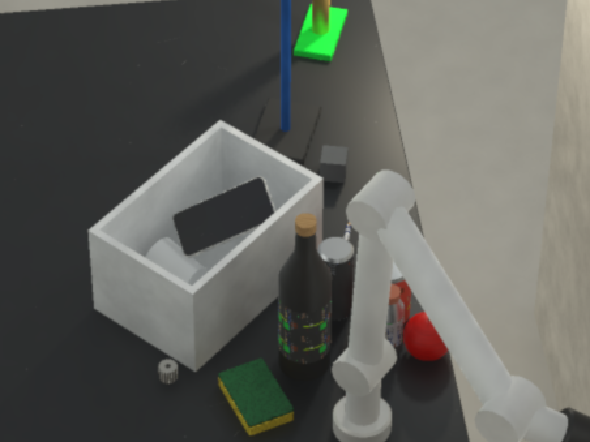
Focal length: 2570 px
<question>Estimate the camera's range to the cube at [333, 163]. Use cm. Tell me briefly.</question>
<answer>403 centimetres.</answer>
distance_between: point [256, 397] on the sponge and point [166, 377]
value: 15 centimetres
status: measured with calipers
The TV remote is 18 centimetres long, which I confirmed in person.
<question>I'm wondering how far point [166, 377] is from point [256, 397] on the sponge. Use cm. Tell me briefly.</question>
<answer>15 centimetres</answer>
